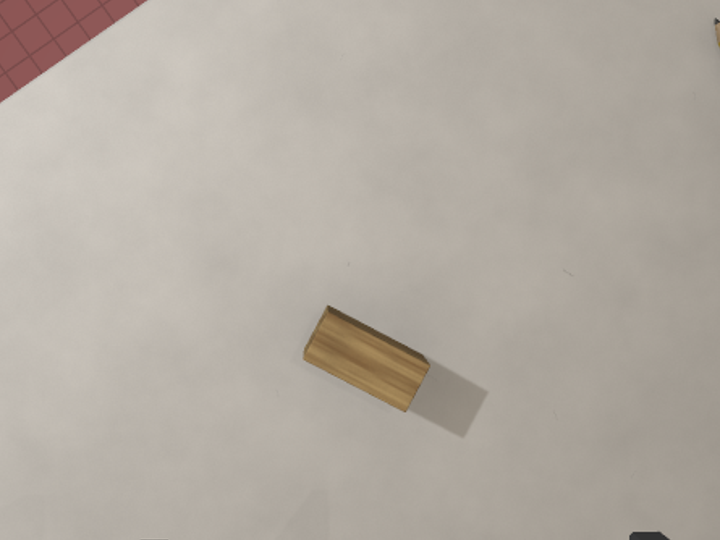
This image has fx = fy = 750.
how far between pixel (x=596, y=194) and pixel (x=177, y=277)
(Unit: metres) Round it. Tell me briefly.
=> Estimated: 0.22 meters.
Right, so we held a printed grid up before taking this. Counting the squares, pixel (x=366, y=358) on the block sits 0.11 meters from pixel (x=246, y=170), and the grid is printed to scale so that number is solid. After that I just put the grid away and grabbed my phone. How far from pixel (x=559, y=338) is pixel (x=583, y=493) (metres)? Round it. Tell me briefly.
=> It comes to 0.08 meters.
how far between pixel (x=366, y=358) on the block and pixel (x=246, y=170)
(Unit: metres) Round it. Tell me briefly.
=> It comes to 0.11 meters.
